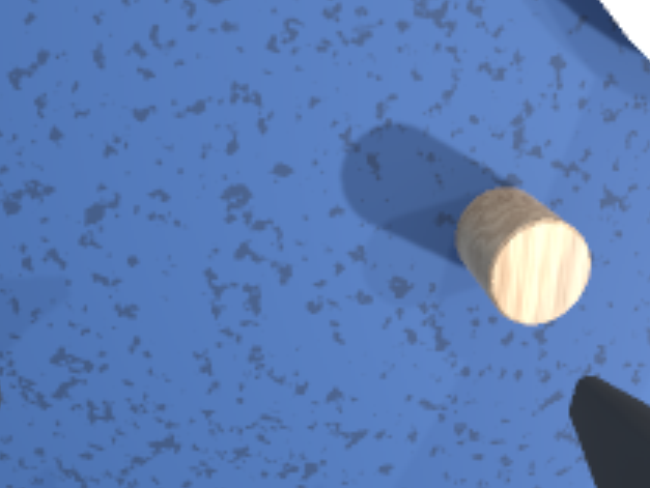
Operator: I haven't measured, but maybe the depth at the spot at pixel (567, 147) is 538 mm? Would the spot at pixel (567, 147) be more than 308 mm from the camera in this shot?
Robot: No.
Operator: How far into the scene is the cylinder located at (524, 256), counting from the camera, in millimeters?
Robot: Close to 227 mm.
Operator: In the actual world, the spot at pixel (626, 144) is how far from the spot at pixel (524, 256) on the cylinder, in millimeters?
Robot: Just about 87 mm.
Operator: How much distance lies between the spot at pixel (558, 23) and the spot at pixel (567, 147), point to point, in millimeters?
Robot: Approximately 53 mm.
